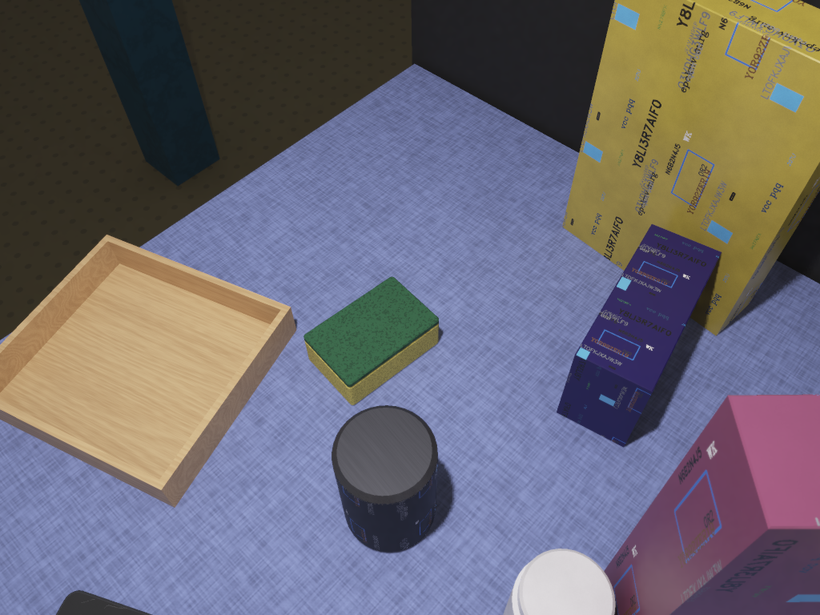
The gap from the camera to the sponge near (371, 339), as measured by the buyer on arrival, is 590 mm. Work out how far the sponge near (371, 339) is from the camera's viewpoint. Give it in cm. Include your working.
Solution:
Depth ~ 59.0 cm (from the question)
No estimate is needed, so the answer is 59.0 cm.
